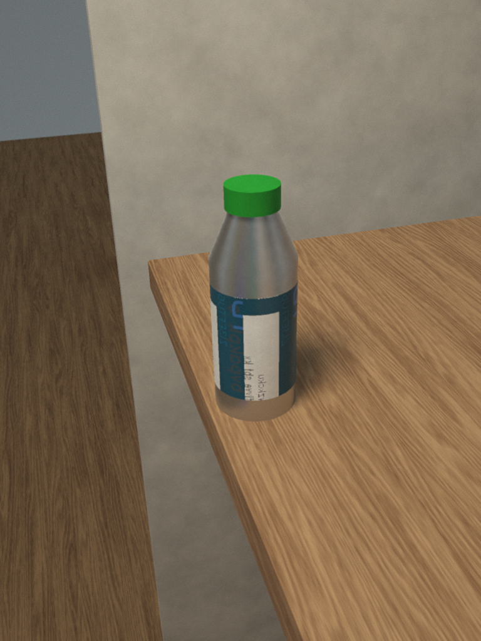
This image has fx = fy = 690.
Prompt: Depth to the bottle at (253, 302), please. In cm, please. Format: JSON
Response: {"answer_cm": 36.2}

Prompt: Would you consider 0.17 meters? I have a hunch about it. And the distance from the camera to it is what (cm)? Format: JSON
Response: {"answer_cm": 36.2}

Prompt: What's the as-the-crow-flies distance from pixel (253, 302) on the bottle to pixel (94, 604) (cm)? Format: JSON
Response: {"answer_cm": 117.9}

